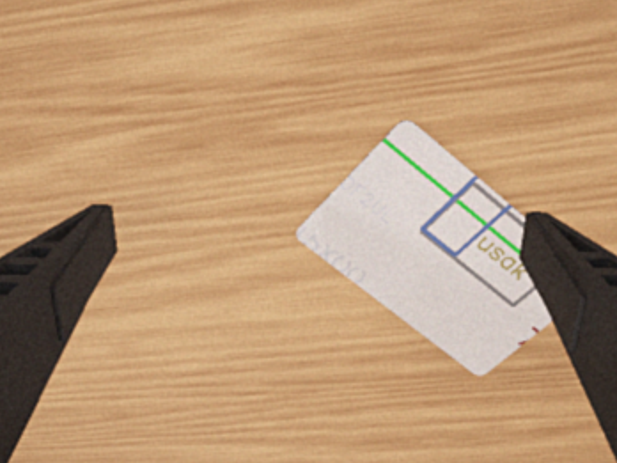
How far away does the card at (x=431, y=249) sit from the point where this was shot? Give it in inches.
~8.2 inches
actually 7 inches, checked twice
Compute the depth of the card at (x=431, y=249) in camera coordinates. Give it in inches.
7 inches
